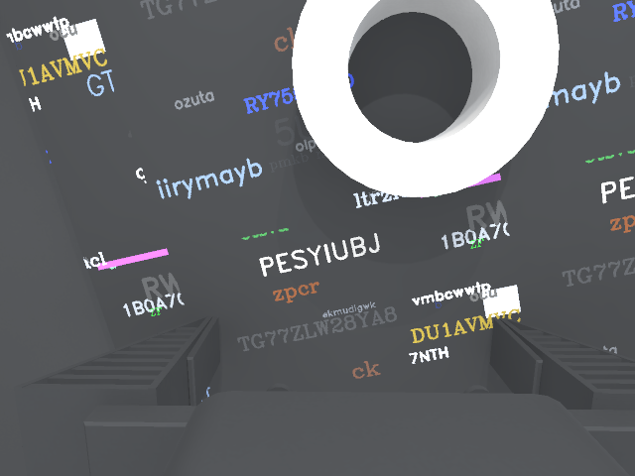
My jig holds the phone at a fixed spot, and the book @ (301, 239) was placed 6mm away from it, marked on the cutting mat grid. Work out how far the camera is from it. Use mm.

I think there's been a mix-up: it looks like 119mm, not 6mm.

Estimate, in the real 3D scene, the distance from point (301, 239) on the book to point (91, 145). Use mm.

about 62mm

